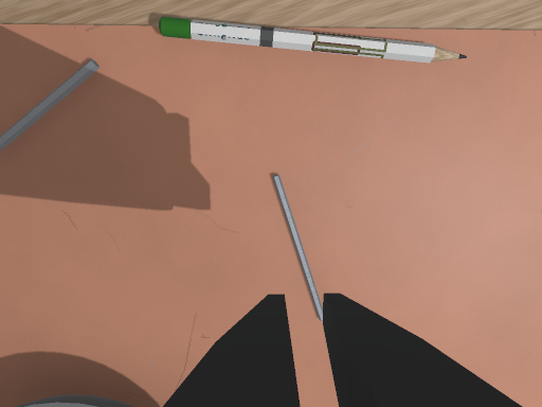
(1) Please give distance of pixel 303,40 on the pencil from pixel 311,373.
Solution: The distance is about 159 millimeters.
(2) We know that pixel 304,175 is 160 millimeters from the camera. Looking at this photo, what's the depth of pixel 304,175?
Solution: The stated value is 160 millimeters.
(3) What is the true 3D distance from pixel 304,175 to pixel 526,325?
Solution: I get 137 millimeters.
